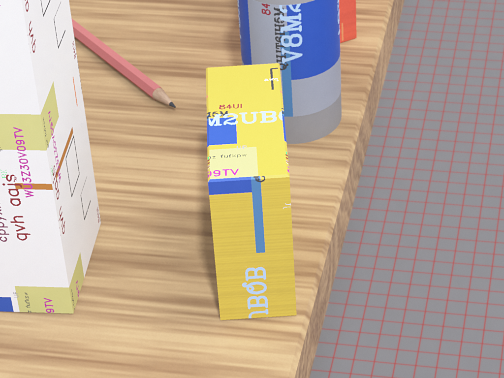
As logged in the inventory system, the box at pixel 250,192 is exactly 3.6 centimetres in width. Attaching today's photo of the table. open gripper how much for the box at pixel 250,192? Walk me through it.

Actual size ≈ 3.6 cm, as given
Answer: 3.6 cm
